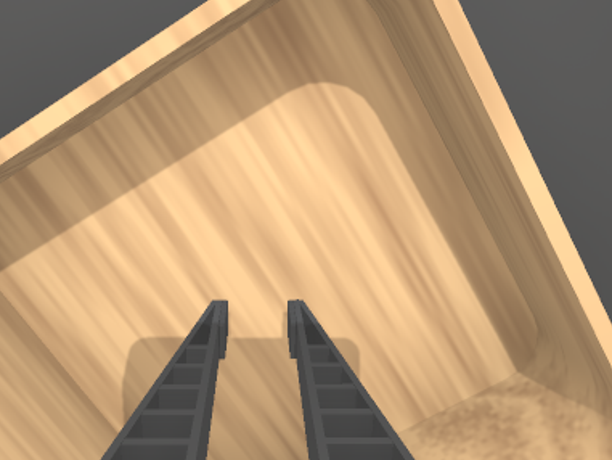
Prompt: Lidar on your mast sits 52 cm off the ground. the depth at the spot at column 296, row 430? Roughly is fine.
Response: approximately 18 cm

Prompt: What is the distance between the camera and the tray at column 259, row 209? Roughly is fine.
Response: approximately 16 cm

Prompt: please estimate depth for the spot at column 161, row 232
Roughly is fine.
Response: approximately 16 cm

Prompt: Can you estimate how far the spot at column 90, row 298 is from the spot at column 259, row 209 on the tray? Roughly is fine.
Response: approximately 6 cm

